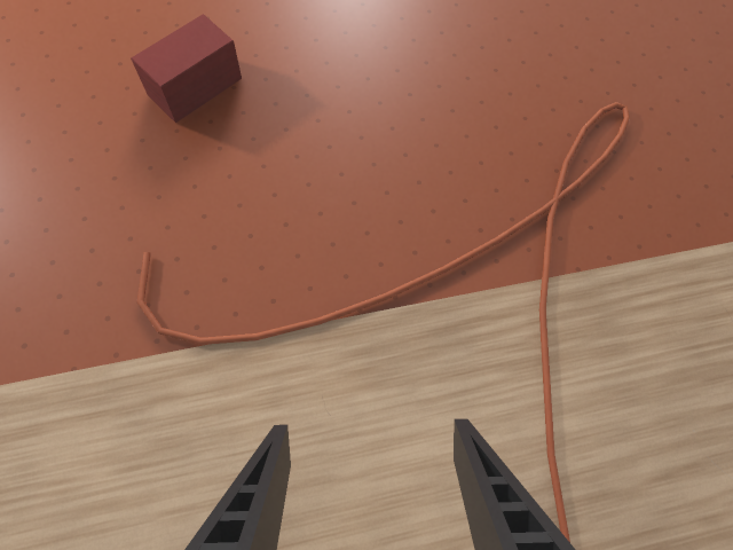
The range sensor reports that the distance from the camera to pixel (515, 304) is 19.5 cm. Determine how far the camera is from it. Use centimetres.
19.5 cm.

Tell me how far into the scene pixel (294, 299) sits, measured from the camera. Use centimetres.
19.3 cm.

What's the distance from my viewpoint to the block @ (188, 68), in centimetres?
20.3 cm.

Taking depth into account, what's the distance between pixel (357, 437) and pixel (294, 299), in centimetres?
5.1 cm.

